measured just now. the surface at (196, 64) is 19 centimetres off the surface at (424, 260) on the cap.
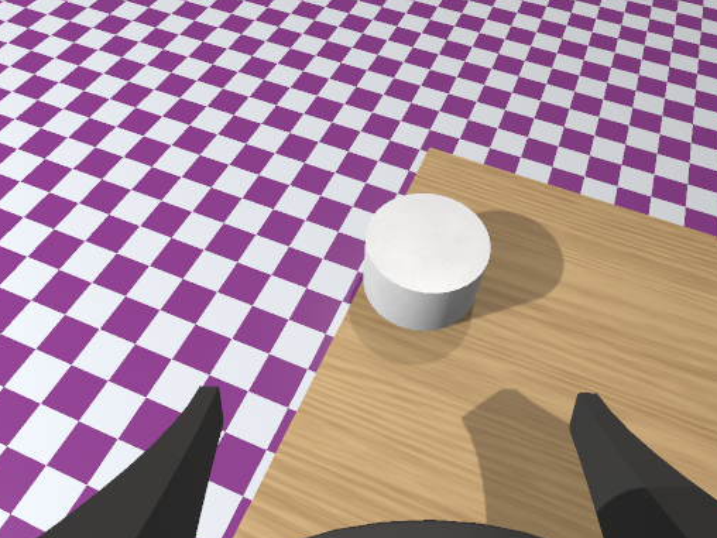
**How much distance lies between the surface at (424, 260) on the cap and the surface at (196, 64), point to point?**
19 centimetres

